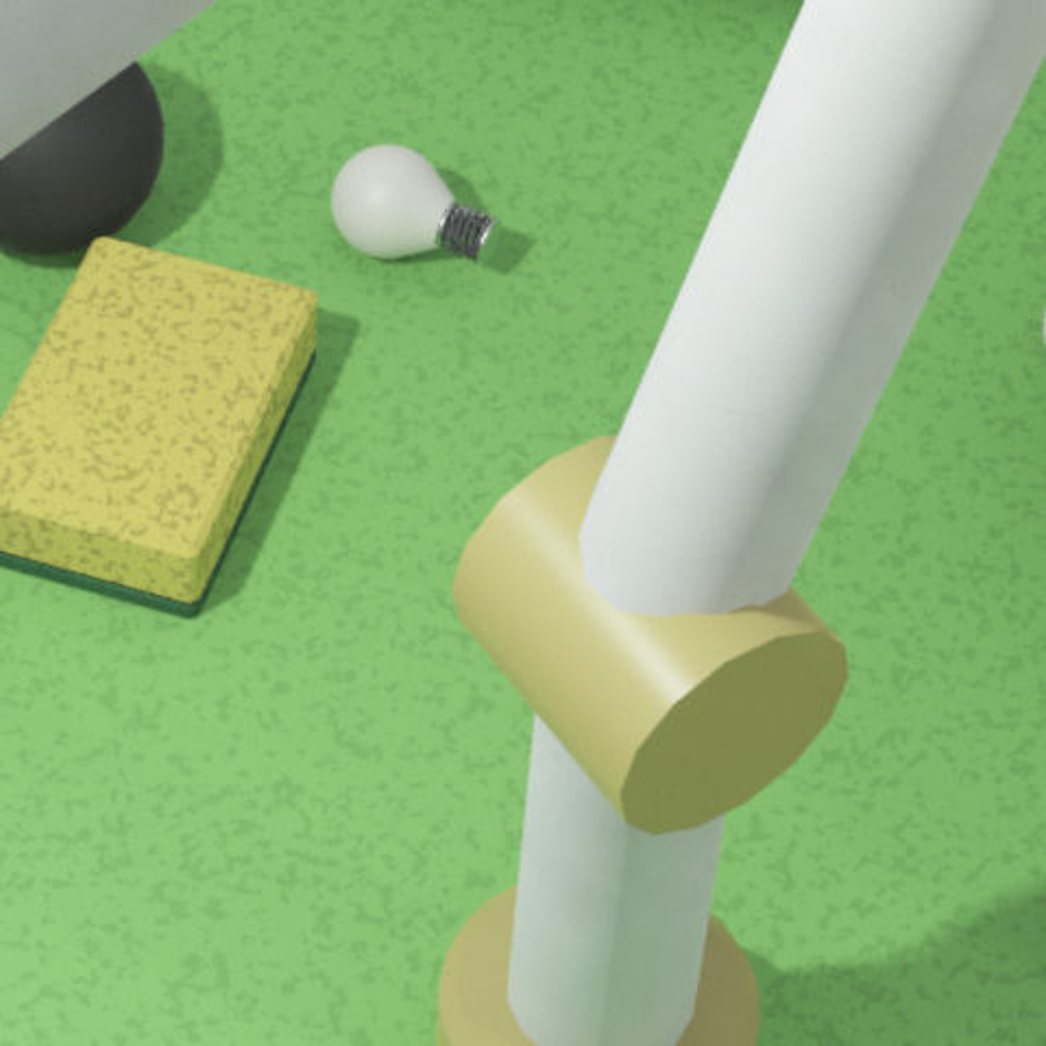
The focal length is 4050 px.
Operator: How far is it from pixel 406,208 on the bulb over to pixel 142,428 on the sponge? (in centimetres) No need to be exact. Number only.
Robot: 11
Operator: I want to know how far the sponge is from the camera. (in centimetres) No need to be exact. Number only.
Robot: 107
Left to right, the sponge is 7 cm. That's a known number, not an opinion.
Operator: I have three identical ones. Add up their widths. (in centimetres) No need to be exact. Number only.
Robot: 21
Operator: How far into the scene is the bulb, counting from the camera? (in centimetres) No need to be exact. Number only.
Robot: 114
